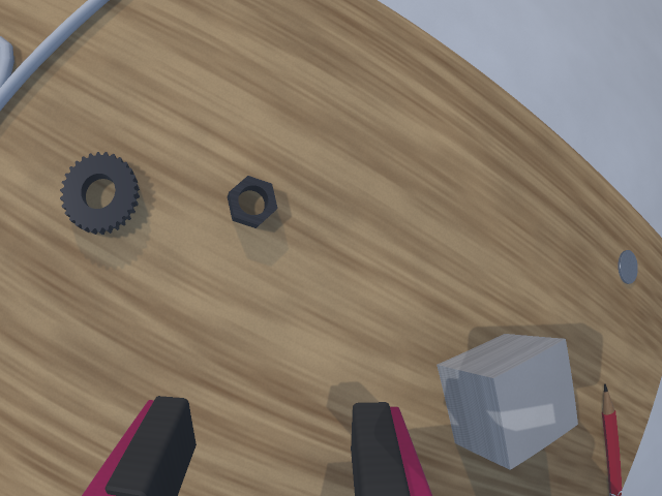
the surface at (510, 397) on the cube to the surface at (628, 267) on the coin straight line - 145 mm.
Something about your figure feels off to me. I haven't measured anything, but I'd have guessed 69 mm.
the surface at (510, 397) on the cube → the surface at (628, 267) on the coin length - 145 mm.
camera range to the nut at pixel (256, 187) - 159 mm.
